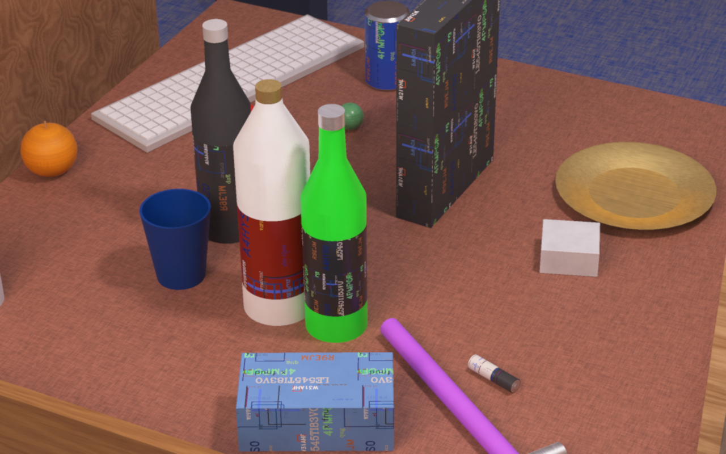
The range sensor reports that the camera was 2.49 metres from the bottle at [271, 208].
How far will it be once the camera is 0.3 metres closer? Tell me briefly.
It works out to 2.19 metres.

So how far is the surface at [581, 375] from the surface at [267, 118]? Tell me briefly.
Straight line: 0.63 metres.

